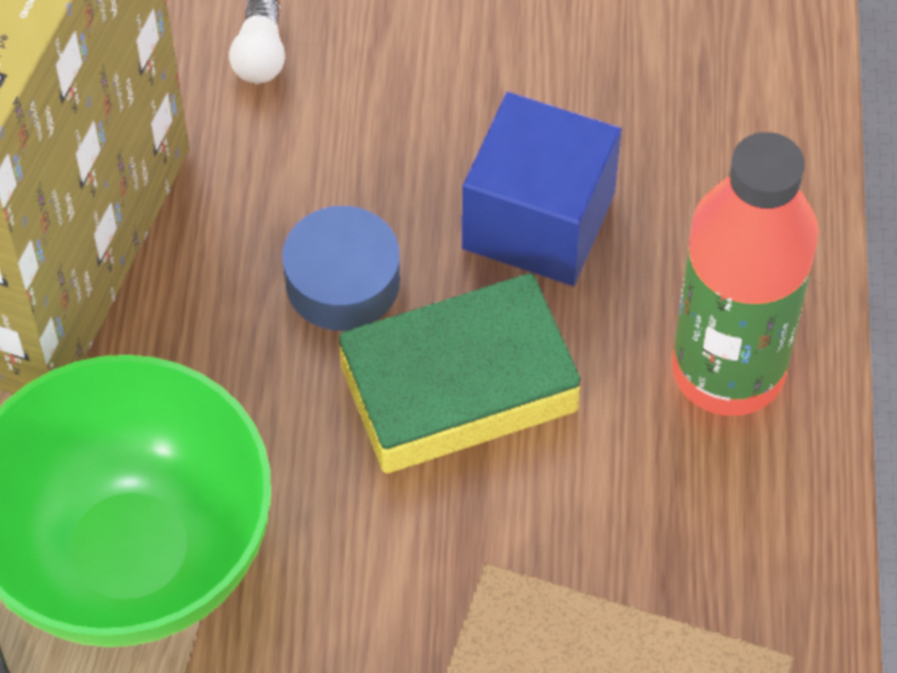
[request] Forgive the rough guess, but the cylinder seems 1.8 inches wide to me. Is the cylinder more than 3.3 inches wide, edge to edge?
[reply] No.
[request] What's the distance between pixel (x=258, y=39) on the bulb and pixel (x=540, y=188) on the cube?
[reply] 7 inches.
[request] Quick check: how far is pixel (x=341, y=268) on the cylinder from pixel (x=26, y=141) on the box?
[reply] 8.1 inches.
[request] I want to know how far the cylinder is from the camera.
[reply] 47.5 inches.
